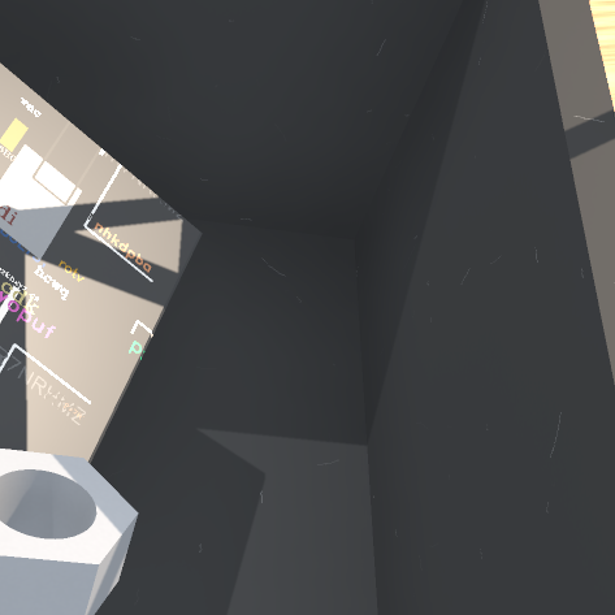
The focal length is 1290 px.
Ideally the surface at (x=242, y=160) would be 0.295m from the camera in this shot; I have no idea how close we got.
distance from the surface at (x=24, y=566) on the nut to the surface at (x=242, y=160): 0.156m
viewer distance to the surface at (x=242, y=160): 0.316m
